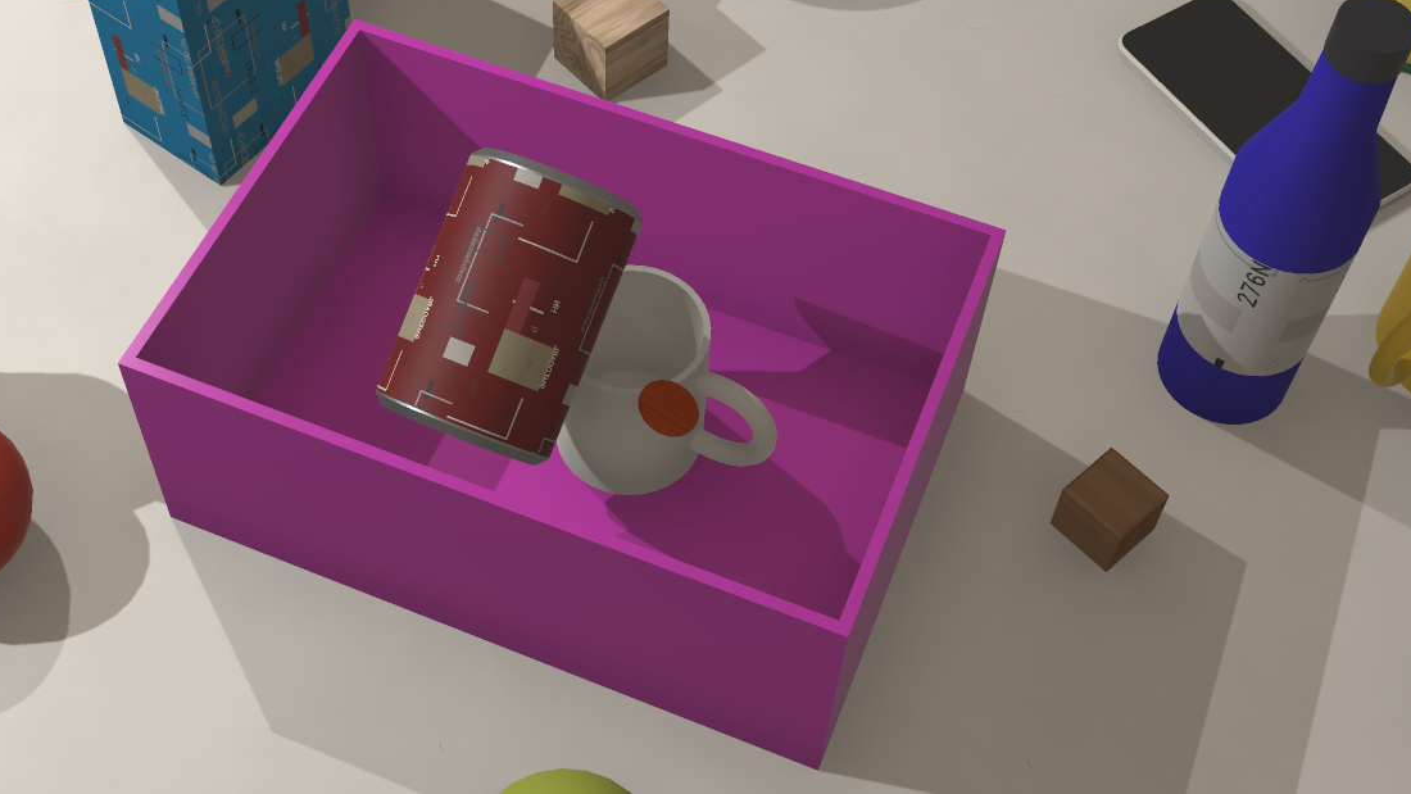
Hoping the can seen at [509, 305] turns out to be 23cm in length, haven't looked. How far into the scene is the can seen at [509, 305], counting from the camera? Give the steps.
True size: about 10.9 cm
Endpoints: (457, 438), (563, 172)
Apparent size = sqrt((563 - 457)^2 + (438 - 172)^2) = 286 px
Focal length: about 2010 px
Depth = focal length * true size / apparent size = 2010 * 10.9 / 286 = 76.6 cm
